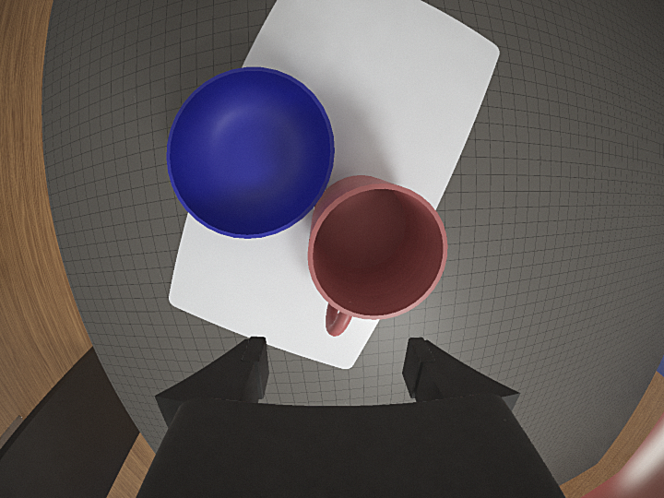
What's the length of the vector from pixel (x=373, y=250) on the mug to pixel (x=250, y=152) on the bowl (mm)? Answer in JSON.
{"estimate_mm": 137}

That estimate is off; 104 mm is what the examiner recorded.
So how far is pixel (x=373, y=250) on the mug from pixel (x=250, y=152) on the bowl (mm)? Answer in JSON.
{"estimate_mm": 104}

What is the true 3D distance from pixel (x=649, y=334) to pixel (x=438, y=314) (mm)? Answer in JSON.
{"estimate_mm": 433}

